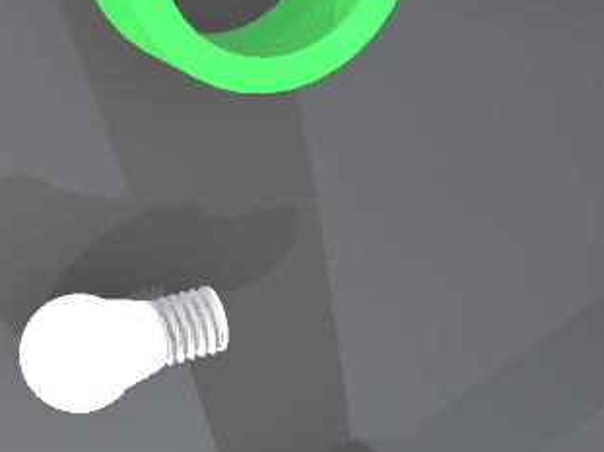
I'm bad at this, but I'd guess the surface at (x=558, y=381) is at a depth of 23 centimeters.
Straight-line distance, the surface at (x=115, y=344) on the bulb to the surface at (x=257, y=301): 8.2 centimeters.
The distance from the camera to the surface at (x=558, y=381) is 51.7 centimeters.
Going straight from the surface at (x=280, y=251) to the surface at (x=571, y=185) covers 13.6 centimeters.
